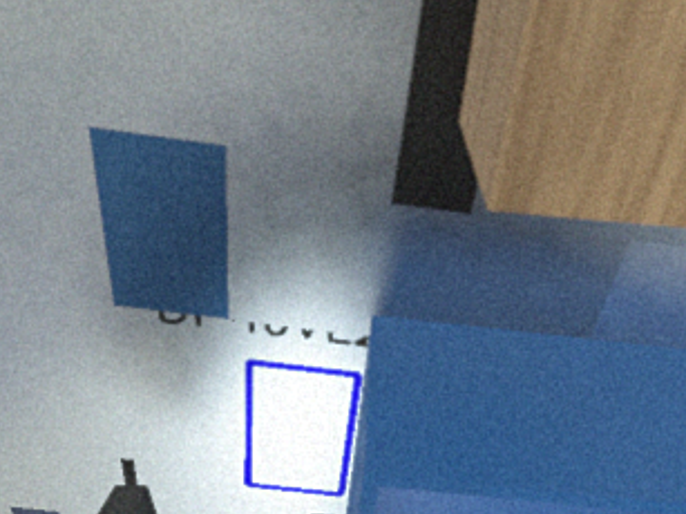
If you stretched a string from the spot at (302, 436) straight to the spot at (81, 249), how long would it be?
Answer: About 5.2 centimetres.
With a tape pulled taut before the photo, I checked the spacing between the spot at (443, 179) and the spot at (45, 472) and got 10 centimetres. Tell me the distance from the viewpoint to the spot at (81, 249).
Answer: 10.1 centimetres.
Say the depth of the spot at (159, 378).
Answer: That's 11.2 centimetres.
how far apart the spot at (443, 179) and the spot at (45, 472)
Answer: No need to estimate: it's 10 centimetres.
